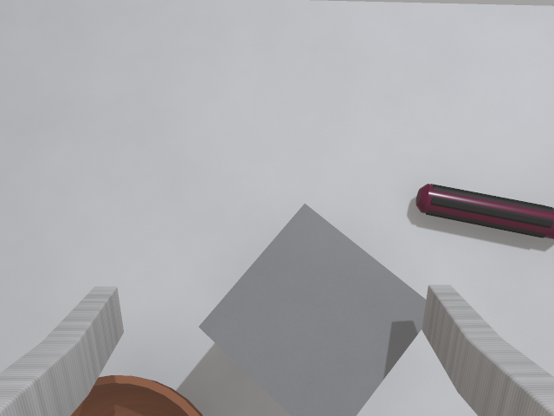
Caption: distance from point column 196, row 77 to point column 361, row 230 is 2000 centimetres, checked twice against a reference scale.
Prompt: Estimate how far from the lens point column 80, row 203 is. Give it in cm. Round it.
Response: Maybe 22 centimetres.

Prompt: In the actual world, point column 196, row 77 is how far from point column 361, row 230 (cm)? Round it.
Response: About 13 centimetres, going by the photo. Is 2000 centimetres a typo?

